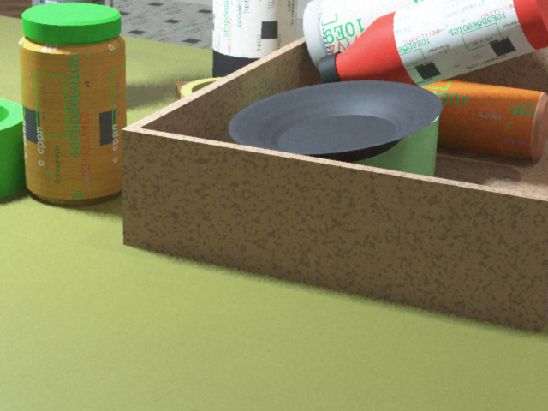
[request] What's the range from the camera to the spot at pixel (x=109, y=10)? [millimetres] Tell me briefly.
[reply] The spot at pixel (x=109, y=10) sits about 756 millimetres away.
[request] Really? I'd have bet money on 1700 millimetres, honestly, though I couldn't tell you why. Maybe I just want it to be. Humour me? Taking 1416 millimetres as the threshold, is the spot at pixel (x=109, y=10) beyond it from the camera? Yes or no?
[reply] No.
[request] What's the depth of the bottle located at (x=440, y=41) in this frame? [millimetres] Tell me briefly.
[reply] It's about 783 millimetres away.
